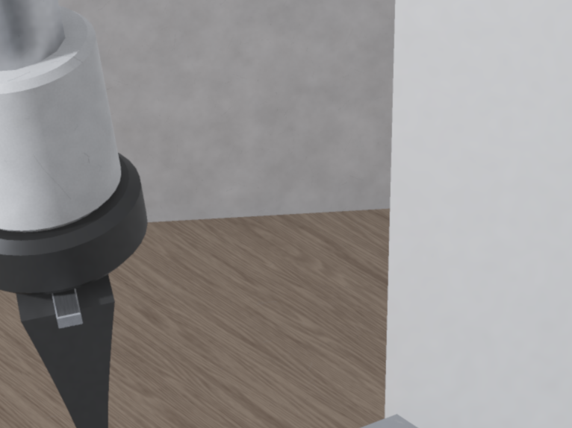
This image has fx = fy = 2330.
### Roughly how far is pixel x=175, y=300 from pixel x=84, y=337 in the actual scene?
Around 217.9 cm.

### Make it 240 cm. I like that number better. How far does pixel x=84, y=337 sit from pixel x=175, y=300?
Around 217.9 cm.

